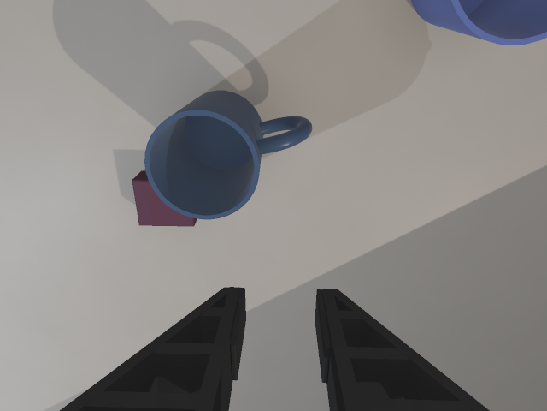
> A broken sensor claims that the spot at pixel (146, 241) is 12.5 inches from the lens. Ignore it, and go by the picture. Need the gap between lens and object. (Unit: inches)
13.3 inches
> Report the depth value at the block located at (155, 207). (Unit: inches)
11.6 inches
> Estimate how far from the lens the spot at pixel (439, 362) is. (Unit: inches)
15.9 inches
